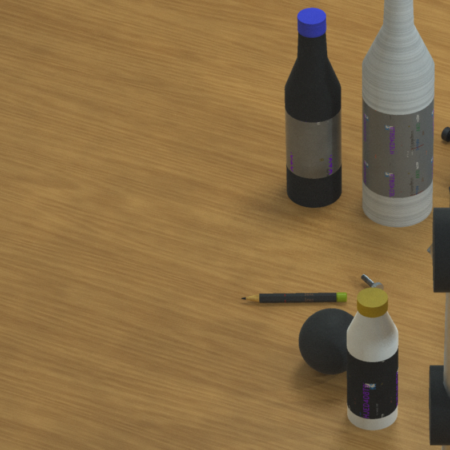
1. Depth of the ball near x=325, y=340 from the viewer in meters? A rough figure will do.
Relative to the camera, the ball near x=325, y=340 sits at a depth of 3.1 m.
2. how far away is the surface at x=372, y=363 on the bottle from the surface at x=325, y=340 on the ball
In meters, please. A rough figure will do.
The Euclidean distance from the surface at x=325, y=340 on the ball to the surface at x=372, y=363 on the bottle measures 0.1 m.
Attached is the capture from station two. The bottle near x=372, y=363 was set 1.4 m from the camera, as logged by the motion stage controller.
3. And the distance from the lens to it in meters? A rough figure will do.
In camera coordinates, the bottle near x=372, y=363 has a depth of 1.4 m.
